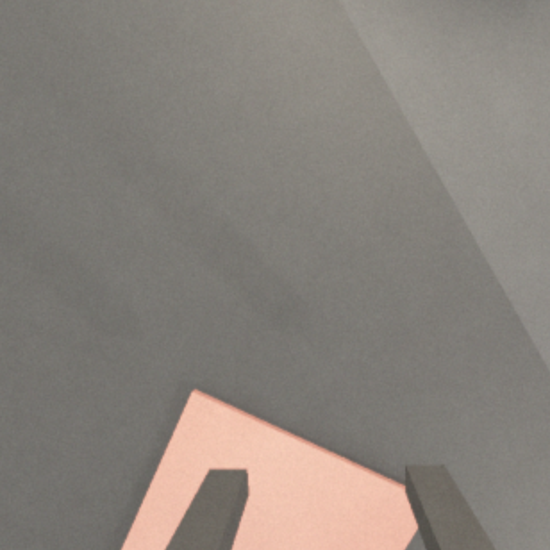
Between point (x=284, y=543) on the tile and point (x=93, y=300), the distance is 122 millimeters.
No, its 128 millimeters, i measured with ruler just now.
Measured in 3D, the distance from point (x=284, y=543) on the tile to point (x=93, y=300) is 128 millimeters.
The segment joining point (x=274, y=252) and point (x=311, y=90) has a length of 56 millimeters.
